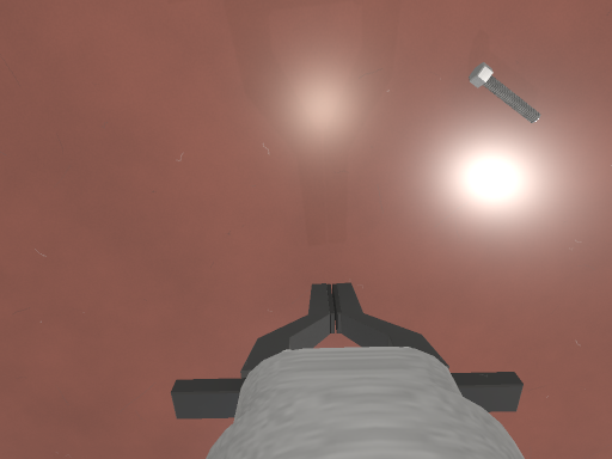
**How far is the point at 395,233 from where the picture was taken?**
Measured from the camera, the point at 395,233 is 171 mm away.

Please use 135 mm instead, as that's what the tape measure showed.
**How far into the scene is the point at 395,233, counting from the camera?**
The depth of the point at 395,233 is 135 mm.

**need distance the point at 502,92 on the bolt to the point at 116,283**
The straight-line distance between the point at 502,92 on the bolt and the point at 116,283 is 157 mm.

